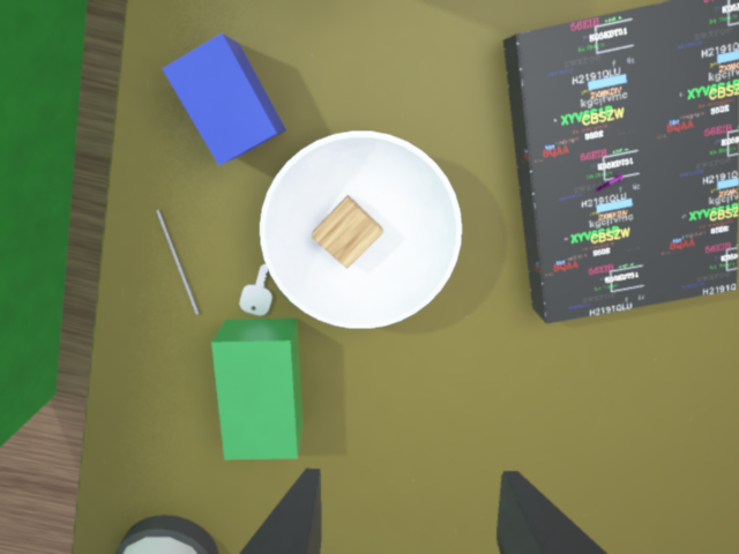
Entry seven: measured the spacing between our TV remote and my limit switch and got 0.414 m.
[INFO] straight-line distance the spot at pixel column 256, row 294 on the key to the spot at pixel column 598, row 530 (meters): 0.372
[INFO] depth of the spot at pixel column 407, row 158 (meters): 0.356
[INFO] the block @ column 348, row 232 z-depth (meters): 0.373
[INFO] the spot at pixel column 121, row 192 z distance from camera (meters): 0.386
